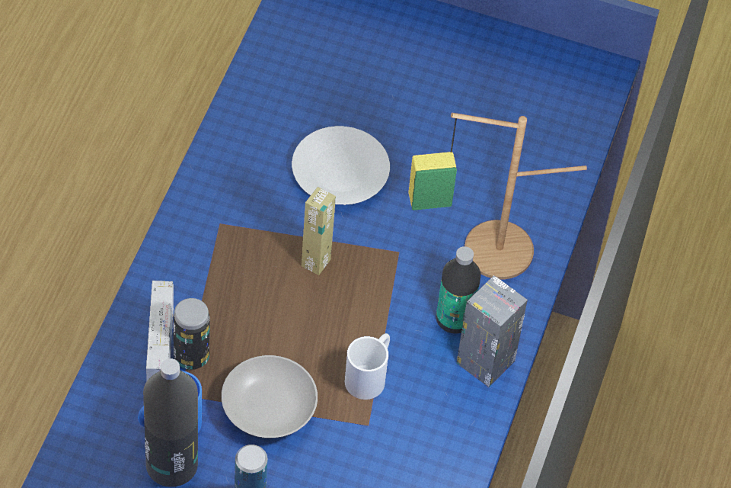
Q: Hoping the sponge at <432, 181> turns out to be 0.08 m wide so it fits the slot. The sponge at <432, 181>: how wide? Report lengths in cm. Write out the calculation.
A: Distance from the camera ≈ 399.1 cm
Endpoints: (409, 183), (454, 178)
Size in the image = √((454 − 409)² + (183 − 178)²) = 45 px
Focal length ≈ 2340 px
Physical size = distance from the camera × size in the image ÷ focal length = 399.1 × 45 ÷ 2340 = 7.7 cm
